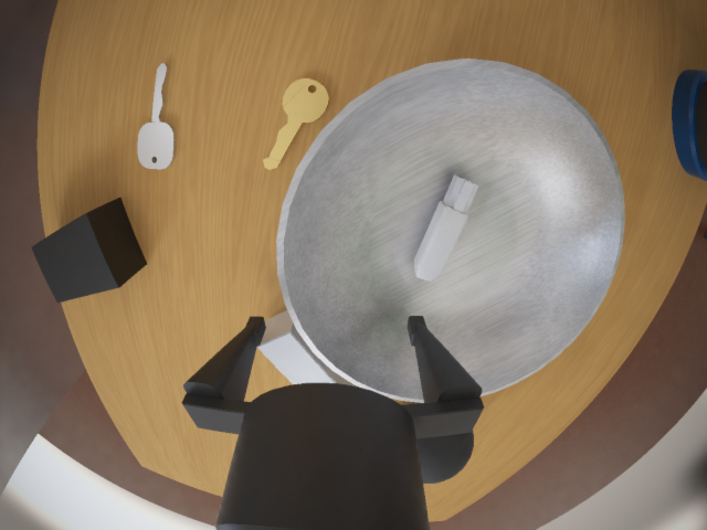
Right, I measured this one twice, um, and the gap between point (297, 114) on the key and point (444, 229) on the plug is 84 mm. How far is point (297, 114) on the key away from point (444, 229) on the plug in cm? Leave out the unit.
8.4

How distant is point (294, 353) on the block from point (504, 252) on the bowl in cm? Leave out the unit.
12.5

